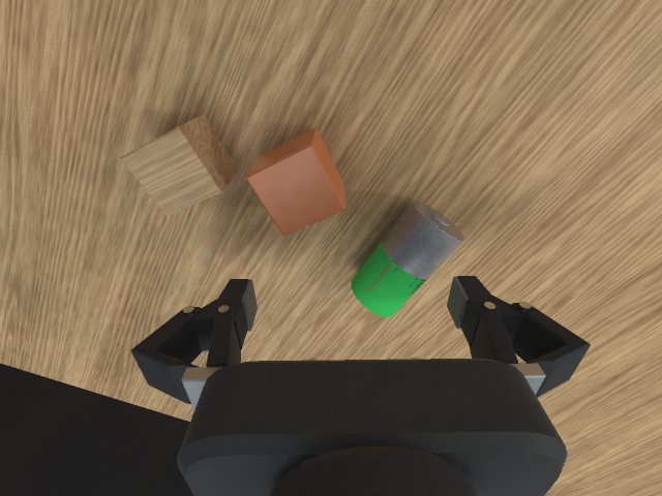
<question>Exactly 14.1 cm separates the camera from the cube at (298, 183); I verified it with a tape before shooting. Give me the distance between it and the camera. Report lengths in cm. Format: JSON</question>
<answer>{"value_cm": 14.1}</answer>
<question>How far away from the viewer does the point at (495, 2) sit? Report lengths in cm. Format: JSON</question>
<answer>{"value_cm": 13.4}</answer>
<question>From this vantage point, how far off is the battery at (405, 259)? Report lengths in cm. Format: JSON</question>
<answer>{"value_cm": 16.5}</answer>
